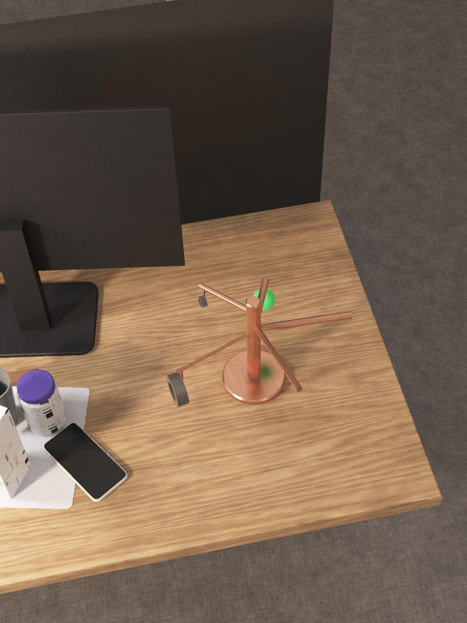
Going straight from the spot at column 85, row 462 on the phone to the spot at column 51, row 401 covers 0.12 m.
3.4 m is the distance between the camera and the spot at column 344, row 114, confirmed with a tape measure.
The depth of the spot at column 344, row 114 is 3.4 m.
